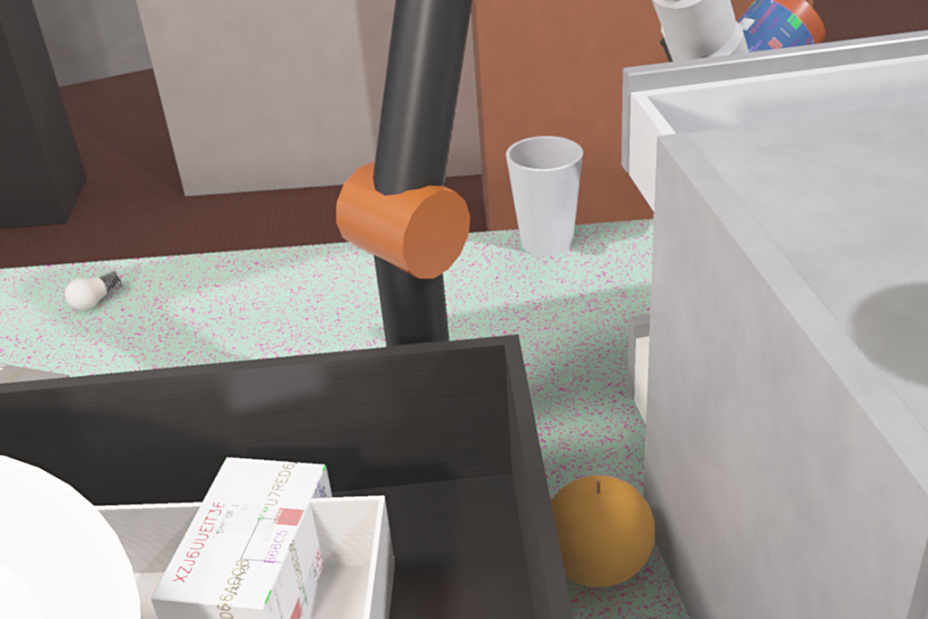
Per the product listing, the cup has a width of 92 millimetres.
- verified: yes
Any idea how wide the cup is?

92 millimetres

